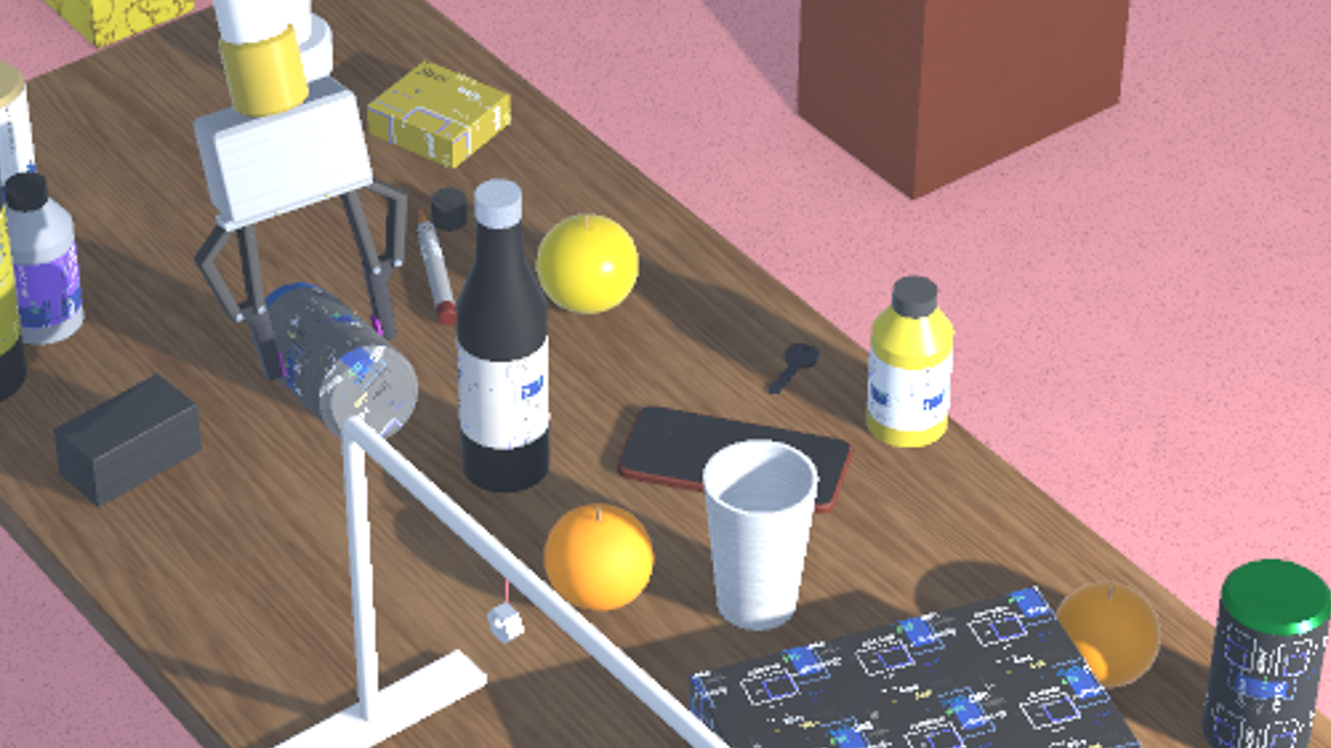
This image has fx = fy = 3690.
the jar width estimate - 0.06 metres
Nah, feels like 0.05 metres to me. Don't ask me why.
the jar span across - 0.06 metres
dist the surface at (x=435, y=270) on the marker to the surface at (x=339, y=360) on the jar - 0.36 metres
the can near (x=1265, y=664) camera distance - 2.21 metres
